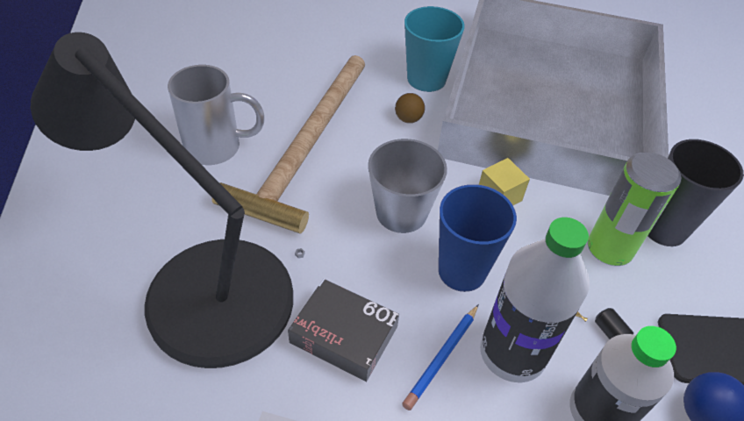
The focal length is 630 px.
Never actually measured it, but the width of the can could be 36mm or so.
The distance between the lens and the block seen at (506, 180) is 734mm.
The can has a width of 50mm.
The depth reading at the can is 635mm.
